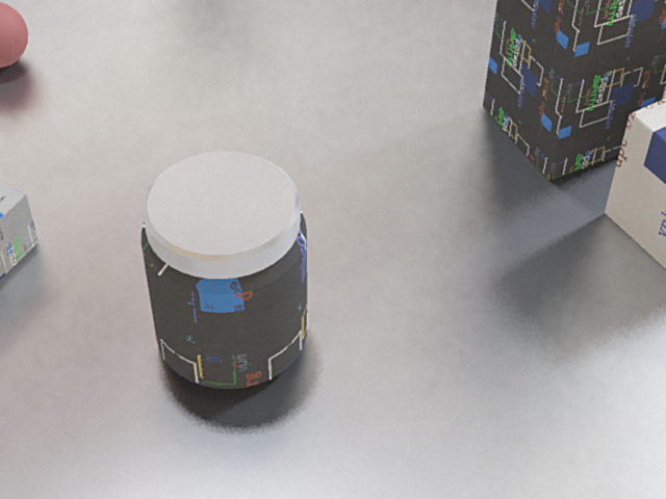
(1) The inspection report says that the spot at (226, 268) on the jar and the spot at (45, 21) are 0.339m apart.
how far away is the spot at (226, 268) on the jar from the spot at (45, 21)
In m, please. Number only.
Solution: 0.339
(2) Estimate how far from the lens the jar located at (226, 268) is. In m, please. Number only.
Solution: 0.494
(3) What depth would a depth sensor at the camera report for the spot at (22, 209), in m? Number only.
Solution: 0.598
